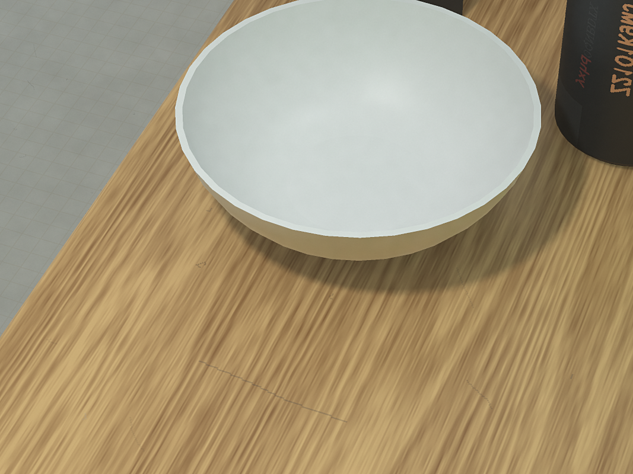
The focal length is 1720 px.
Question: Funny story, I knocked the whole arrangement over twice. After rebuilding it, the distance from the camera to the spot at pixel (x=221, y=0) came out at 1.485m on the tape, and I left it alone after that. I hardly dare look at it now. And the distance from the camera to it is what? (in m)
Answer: 1.485m

